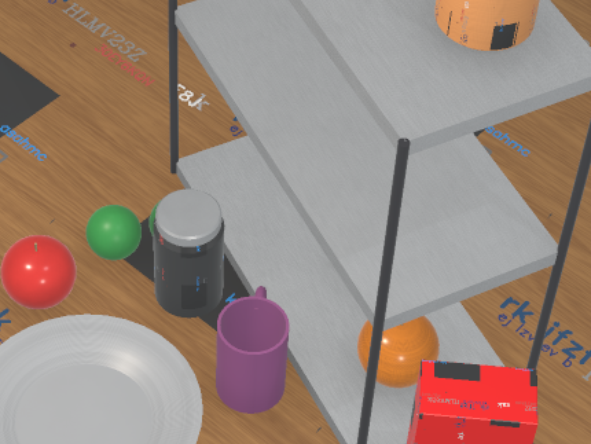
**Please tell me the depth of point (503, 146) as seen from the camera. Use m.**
1.91

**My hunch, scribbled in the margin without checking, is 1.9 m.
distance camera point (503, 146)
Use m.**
1.91

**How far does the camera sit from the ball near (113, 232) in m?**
1.74

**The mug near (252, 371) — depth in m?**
1.62

